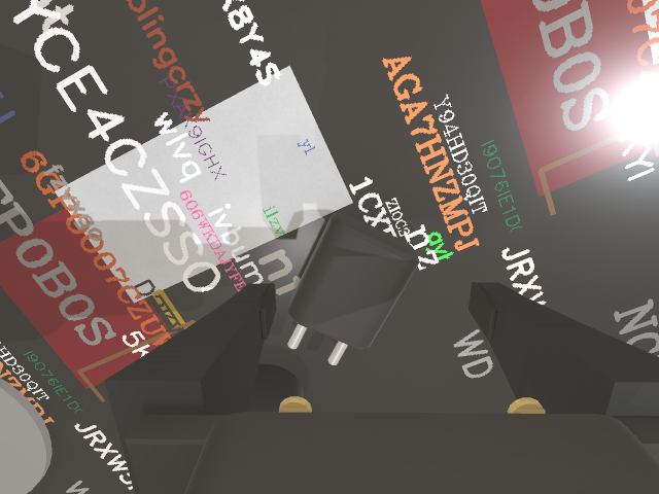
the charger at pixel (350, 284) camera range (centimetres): 13.9
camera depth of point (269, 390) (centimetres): 16.2
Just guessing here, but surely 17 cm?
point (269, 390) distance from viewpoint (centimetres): 16.2
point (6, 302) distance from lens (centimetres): 16.9
